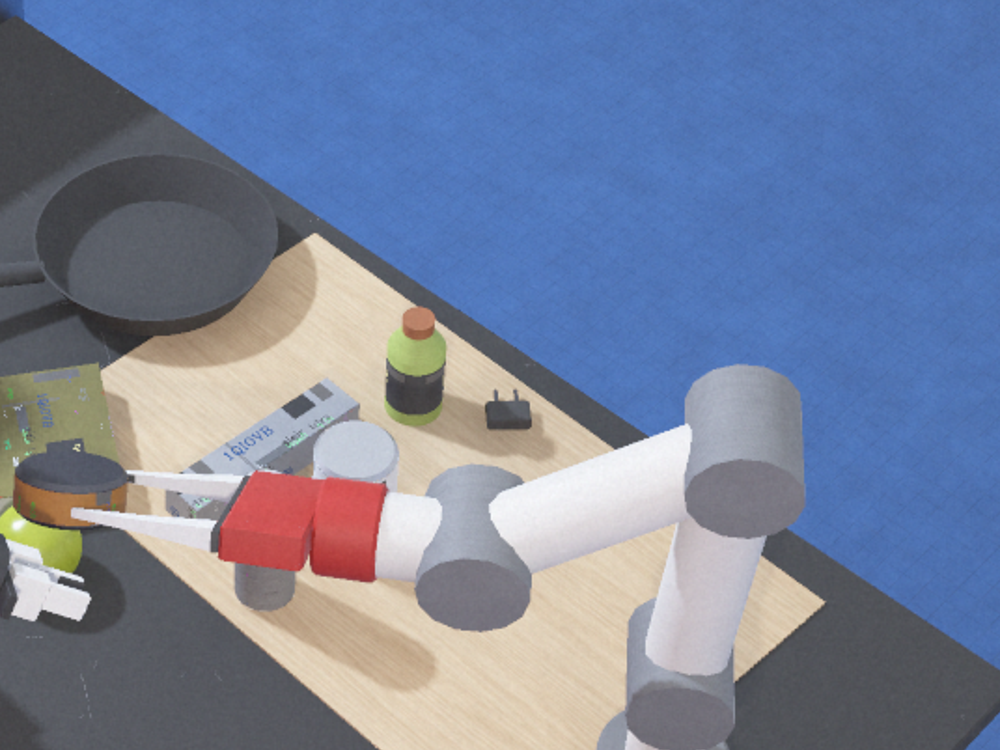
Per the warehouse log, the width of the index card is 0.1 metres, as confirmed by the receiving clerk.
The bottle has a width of 0.05 metres.
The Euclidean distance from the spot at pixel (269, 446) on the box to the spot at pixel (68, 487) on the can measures 0.44 metres.
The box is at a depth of 2.24 metres.
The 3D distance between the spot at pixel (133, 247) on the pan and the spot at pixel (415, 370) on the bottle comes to 0.36 metres.
